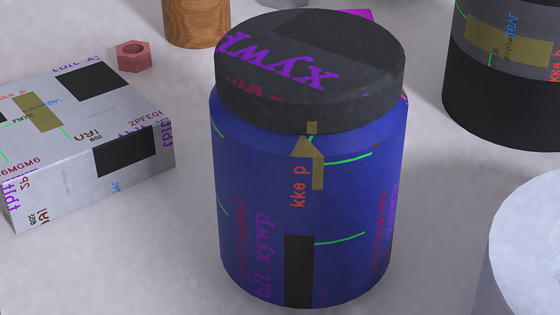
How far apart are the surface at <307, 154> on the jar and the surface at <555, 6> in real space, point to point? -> about 152 millimetres
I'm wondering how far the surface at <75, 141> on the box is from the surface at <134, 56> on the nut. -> about 110 millimetres
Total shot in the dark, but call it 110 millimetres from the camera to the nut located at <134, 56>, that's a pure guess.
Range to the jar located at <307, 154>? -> about 229 millimetres
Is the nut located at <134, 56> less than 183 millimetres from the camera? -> no
